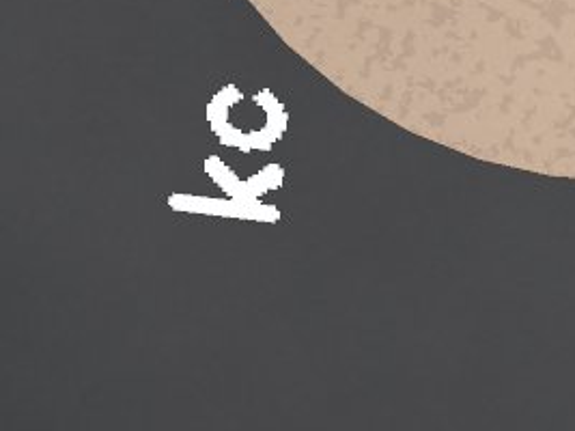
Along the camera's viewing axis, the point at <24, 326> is 200 mm out.
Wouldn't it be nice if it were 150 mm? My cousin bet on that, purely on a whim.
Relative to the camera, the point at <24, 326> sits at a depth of 200 mm.
